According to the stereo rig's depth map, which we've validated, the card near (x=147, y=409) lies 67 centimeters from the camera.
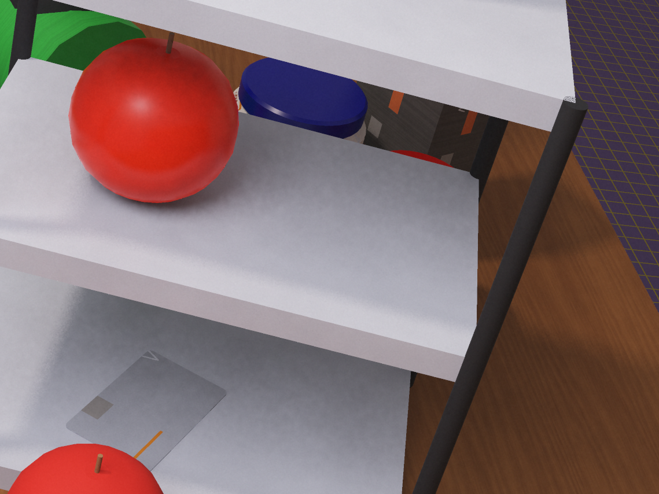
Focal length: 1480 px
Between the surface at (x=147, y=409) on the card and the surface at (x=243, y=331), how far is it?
8.1 centimeters.

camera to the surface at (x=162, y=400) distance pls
67.7 centimeters.

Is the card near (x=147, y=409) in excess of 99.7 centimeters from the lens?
No.

